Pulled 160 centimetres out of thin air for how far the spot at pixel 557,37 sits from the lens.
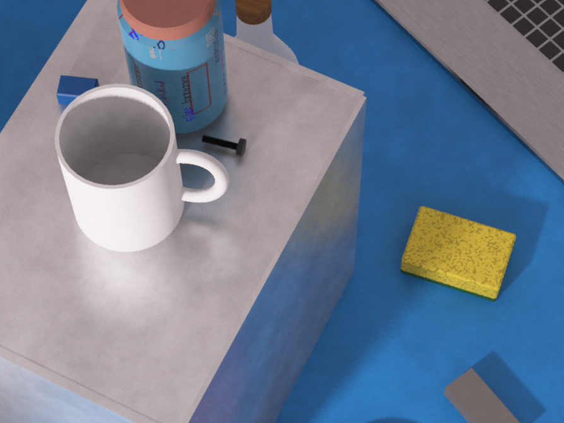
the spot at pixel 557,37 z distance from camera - 162.6 centimetres
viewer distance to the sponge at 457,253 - 150.1 centimetres
